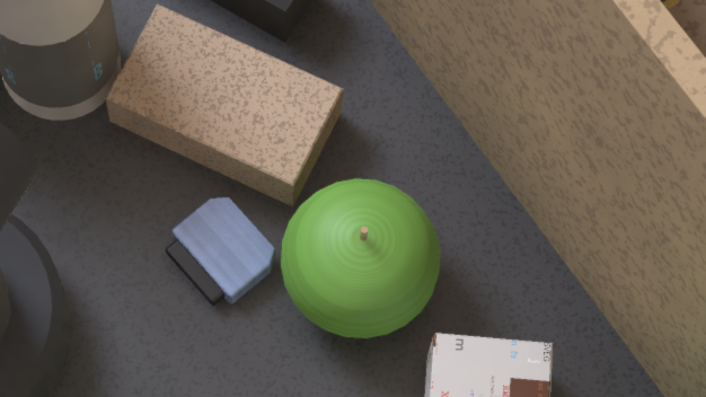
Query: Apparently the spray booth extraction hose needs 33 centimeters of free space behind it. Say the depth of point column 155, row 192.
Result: Its depth is about 86.4 centimeters.
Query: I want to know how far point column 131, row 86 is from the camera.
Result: The depth is 84.6 centimeters.
